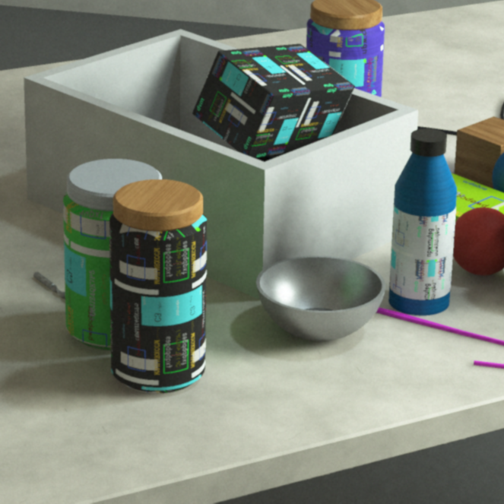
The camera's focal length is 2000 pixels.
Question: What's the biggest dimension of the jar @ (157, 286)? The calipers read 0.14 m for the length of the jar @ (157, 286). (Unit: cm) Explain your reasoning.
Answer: Physical span ≈ 14.0 cm, as given
So the length is 14.0 cm.
